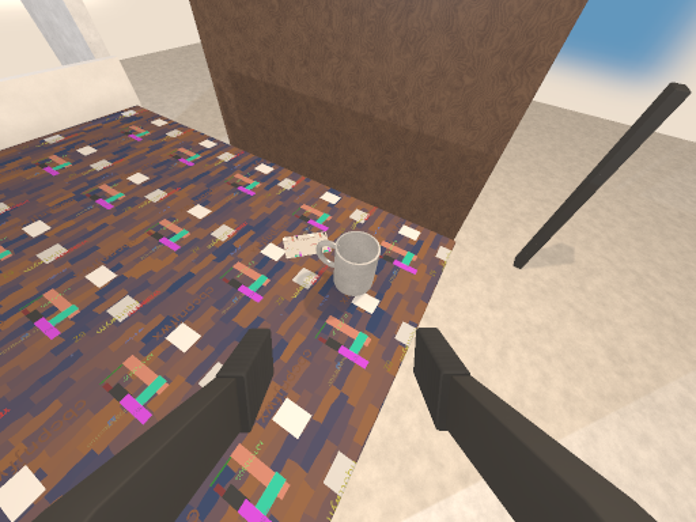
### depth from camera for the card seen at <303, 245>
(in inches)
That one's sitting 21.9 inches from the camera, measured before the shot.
21.9 inches

